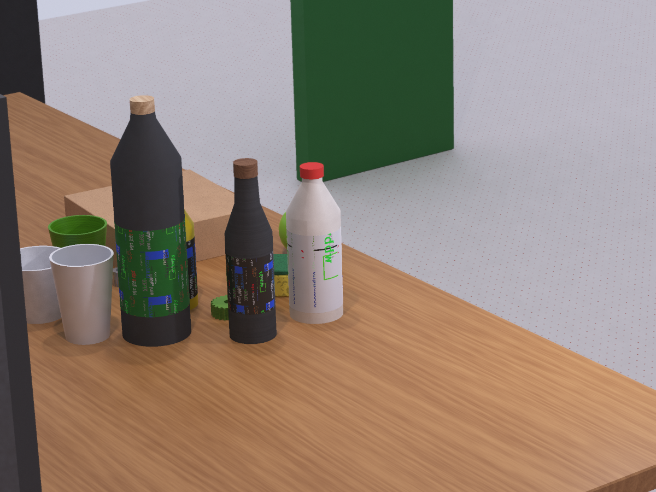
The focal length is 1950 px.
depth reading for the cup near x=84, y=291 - 2.43m
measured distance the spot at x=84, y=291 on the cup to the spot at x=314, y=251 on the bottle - 0.29m
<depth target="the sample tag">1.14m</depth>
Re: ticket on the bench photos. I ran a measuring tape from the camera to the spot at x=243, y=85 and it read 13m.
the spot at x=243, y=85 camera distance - 13m
